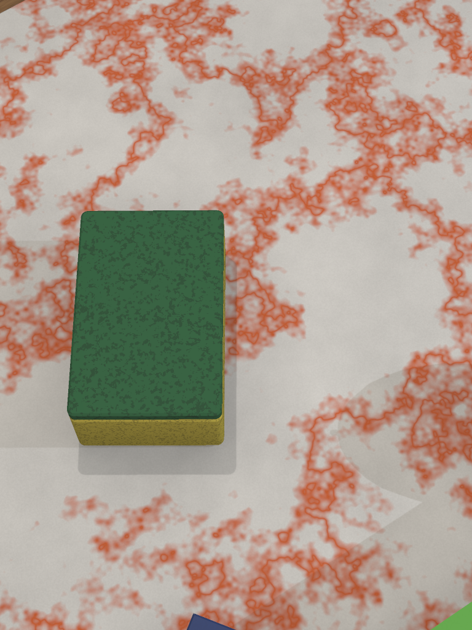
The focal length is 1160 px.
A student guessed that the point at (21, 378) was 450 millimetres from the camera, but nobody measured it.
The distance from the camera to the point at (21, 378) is 544 millimetres.
